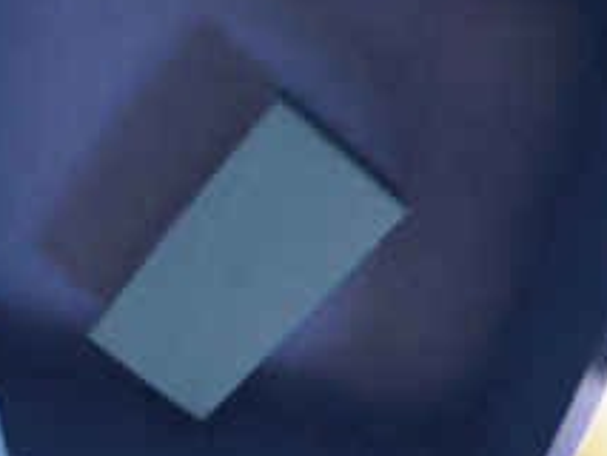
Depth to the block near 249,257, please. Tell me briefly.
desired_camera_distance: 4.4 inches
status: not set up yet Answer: Approximately 4.2 inches.
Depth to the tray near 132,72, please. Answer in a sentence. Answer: The tray near 132,72 sits about 4.5 inches away.
